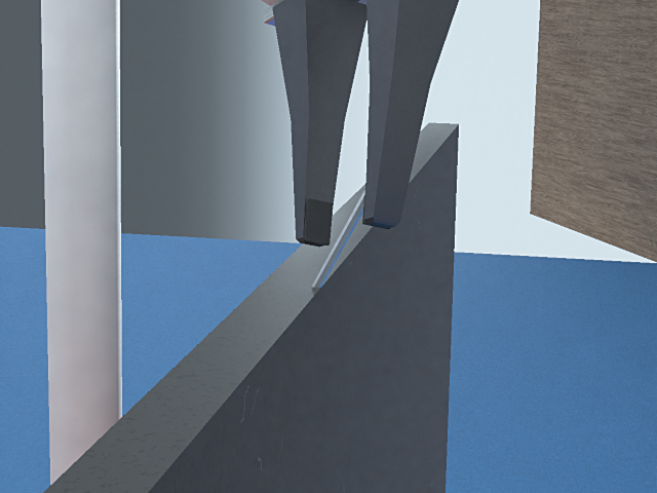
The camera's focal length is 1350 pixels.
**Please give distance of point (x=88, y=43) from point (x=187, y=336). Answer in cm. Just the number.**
333.5

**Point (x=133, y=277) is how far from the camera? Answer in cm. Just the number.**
473

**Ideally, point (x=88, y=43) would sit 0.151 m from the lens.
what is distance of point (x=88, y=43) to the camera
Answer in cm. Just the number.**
70.4

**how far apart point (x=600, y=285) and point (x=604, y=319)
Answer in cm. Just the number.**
48.6

